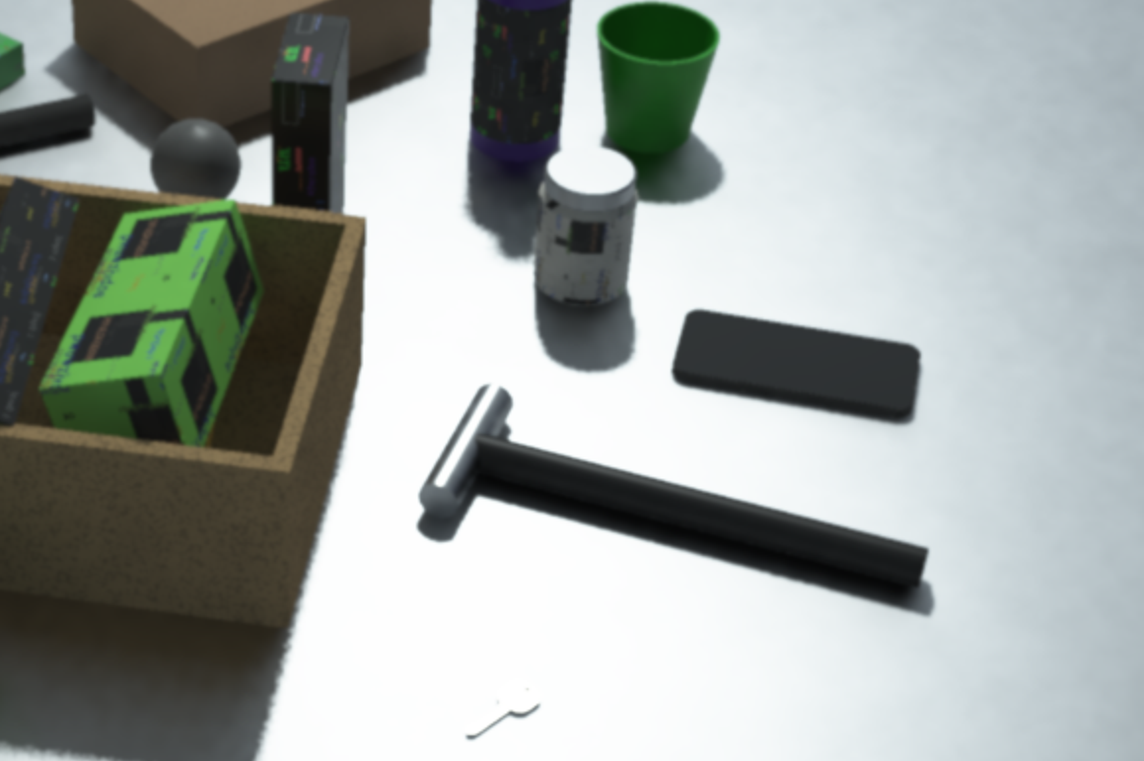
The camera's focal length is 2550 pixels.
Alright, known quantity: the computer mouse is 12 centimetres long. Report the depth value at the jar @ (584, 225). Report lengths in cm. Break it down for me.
Physical size ≈ 10.7 cm
Edges: (579, 305), (592, 148)
Size in the image = √((592 − 579)² + (305 − 148)²) = 158 px
Distance = focal length × physical size / size in the image = 2550 × 10.7 / 158 = 172.7 cm
